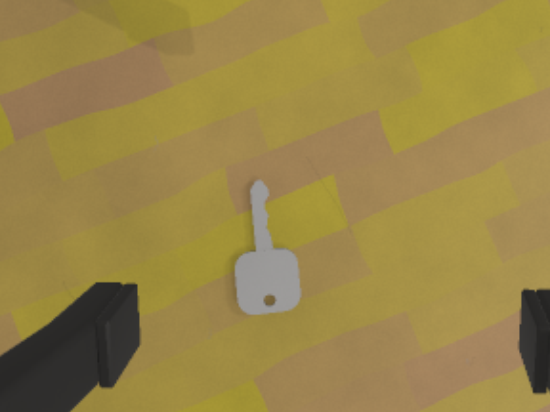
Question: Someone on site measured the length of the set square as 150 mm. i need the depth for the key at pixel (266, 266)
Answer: Approximately 272 mm.

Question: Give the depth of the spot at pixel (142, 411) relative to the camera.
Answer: Approximately 276 mm.

